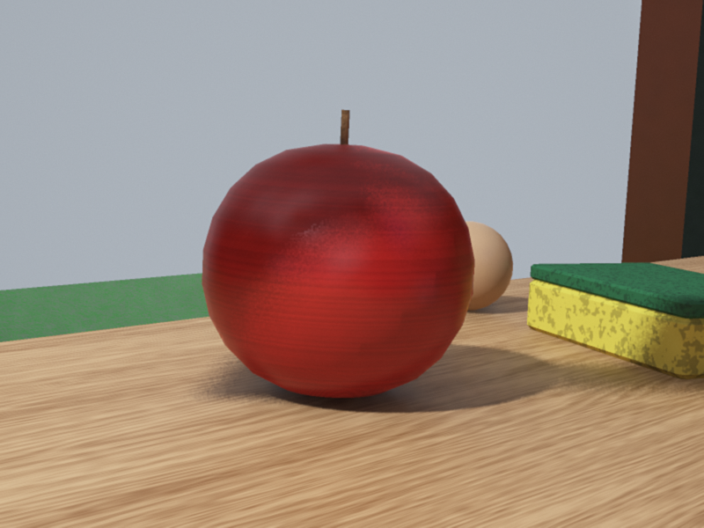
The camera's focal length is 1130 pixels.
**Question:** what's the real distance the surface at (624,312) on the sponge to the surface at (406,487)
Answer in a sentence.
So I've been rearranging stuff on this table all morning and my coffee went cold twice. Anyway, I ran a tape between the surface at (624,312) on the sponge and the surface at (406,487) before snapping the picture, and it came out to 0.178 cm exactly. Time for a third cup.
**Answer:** 0.178 cm can't be right. It looks like about 0.178 m.

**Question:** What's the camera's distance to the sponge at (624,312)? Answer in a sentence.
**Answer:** The camera is 0.408 m from the sponge at (624,312).

